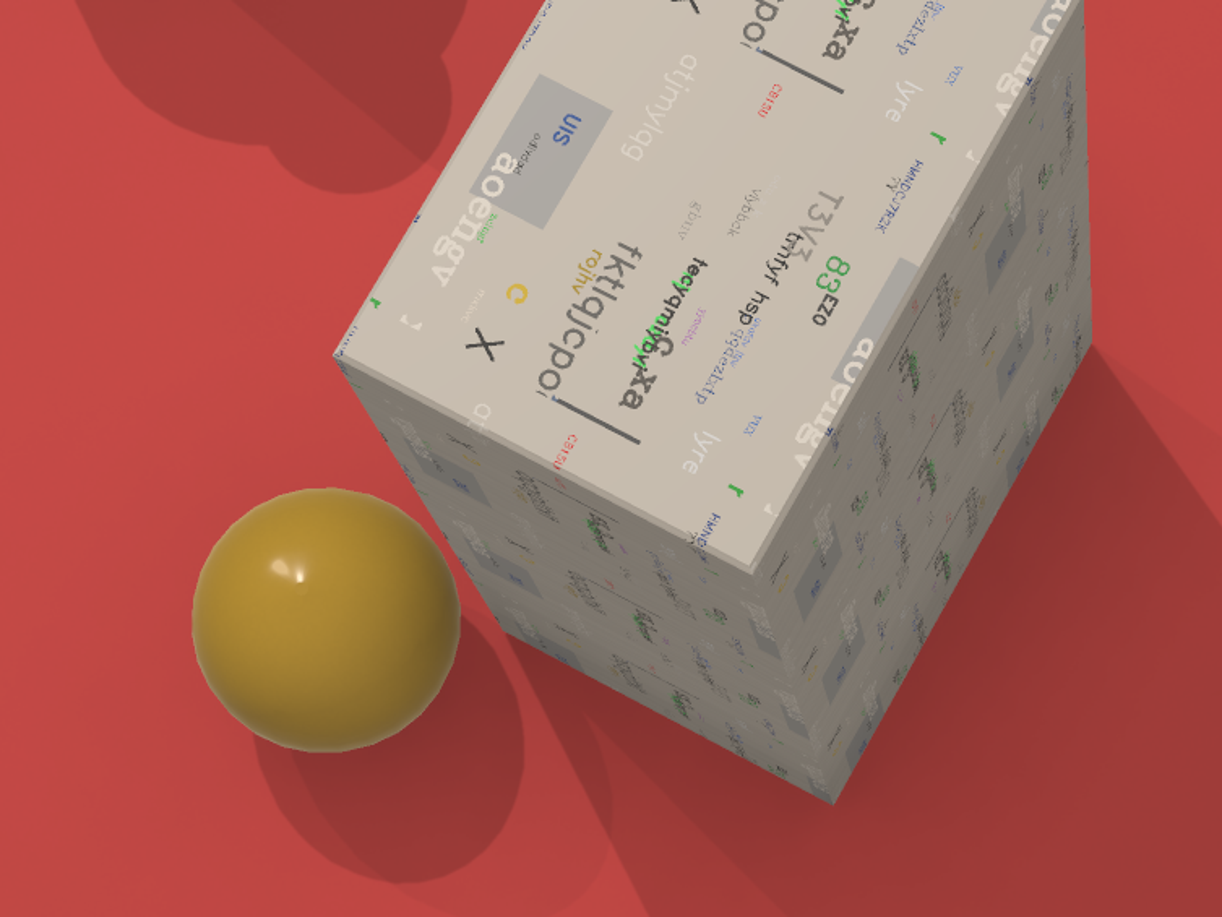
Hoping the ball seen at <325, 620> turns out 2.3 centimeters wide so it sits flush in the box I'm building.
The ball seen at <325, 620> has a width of 4.2 centimeters.
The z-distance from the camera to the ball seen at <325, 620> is 65.9 centimeters.
